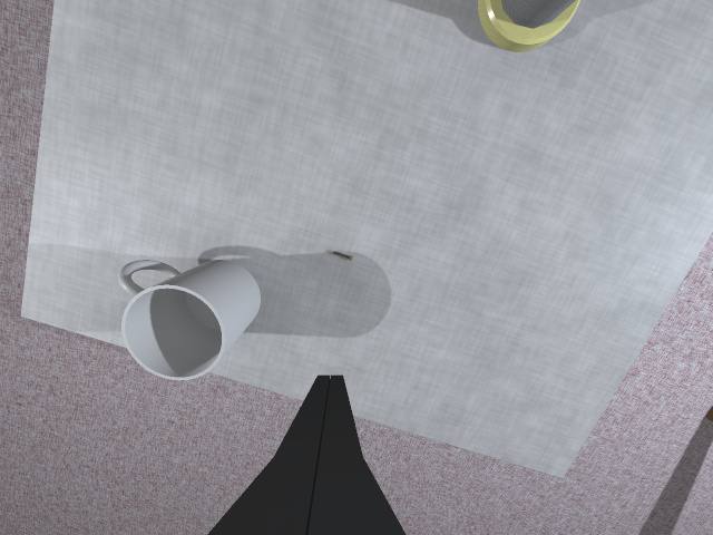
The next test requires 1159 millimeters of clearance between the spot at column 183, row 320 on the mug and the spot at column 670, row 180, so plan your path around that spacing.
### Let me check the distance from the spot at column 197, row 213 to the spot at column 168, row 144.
Roughly 76 millimeters.

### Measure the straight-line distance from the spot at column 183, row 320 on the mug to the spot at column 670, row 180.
My estimate is 562 millimeters.

